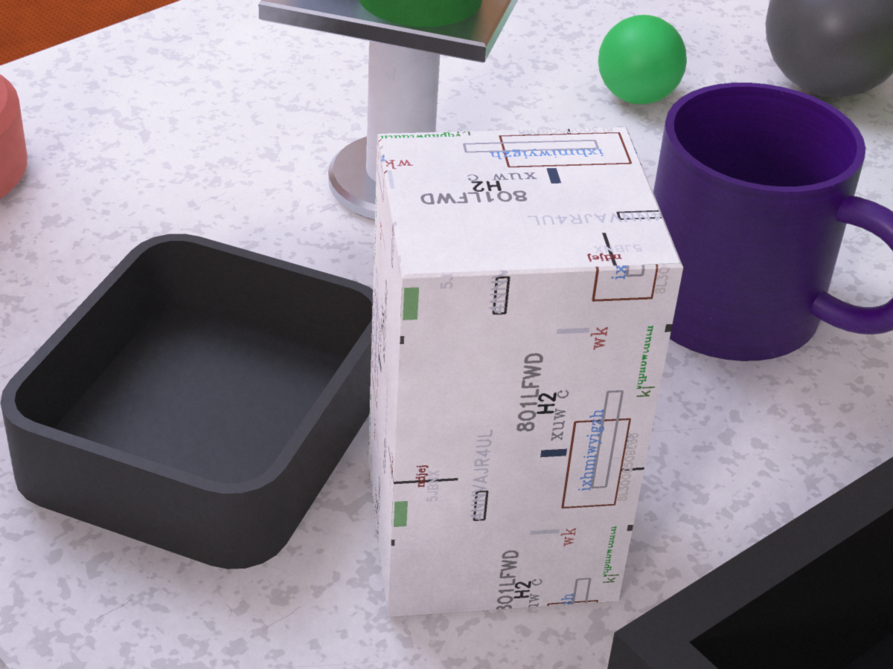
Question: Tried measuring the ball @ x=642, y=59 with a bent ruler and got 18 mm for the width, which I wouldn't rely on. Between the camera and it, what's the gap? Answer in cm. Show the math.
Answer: True span ~ 3.9 cm
Opposite edges: (598, 59), (686, 59)
Apparent span = 686 - 598 = 88 px
Focal length ~ 1530 px
Depth = focal length * true span / apparent span = 1530 * 3.9 / 88 = 67.8 cm
